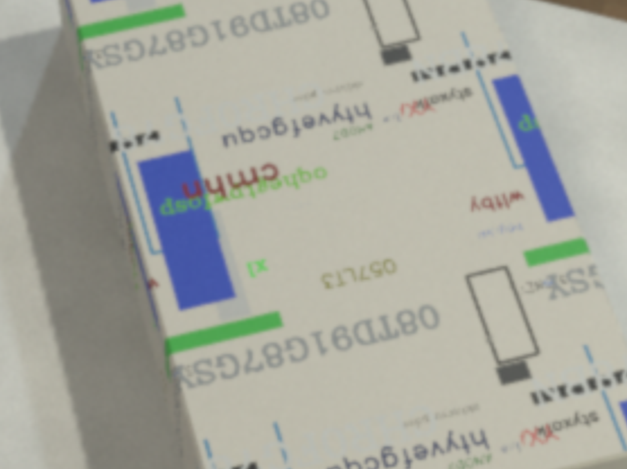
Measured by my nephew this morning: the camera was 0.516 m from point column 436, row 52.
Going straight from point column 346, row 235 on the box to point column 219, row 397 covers 0.051 m.
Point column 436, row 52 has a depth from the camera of 0.516 m.
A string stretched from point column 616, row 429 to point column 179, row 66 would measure 0.138 m.
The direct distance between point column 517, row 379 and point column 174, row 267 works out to 0.083 m.
